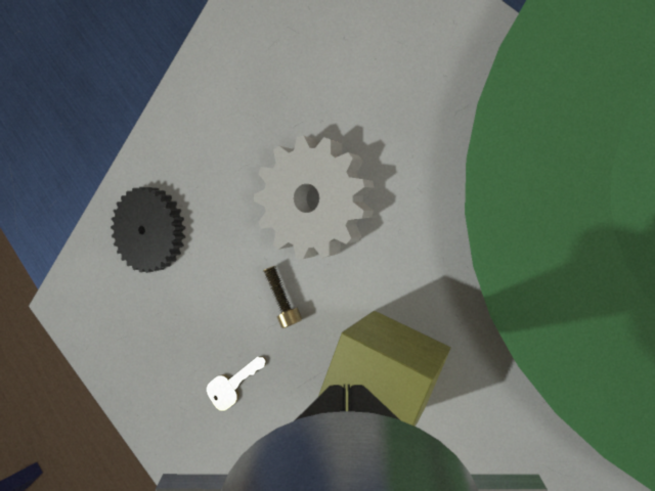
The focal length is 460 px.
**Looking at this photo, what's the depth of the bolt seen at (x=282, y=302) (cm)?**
Approx. 24.5 cm.

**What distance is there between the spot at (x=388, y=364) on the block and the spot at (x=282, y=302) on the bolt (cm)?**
Approx. 7.9 cm.

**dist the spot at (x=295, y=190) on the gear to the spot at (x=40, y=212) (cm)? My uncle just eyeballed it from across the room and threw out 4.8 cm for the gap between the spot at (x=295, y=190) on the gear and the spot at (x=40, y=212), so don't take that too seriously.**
Approx. 21.9 cm.

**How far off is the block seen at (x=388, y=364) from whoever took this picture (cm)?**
Approx. 18.5 cm.

